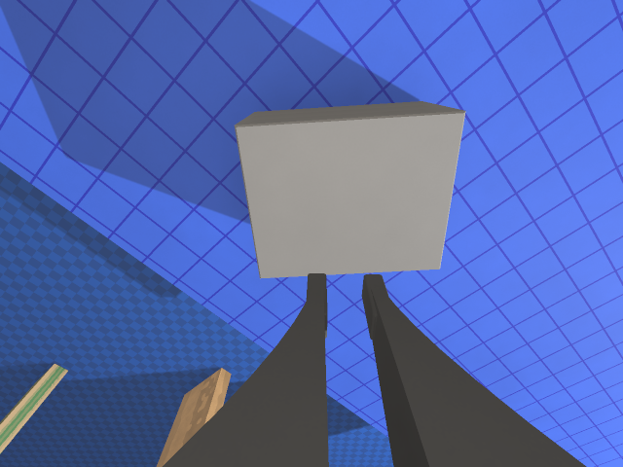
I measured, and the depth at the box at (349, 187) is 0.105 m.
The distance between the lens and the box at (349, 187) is 0.105 m.
